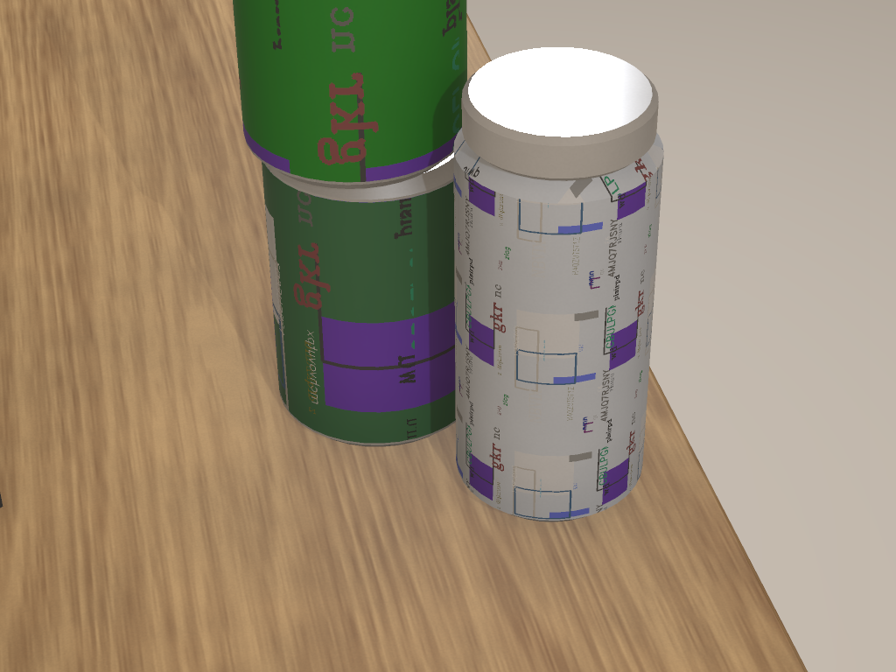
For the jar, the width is 6.3 cm.
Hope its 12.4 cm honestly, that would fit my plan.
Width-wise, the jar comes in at 6.3 cm.
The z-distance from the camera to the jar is 57.8 cm.
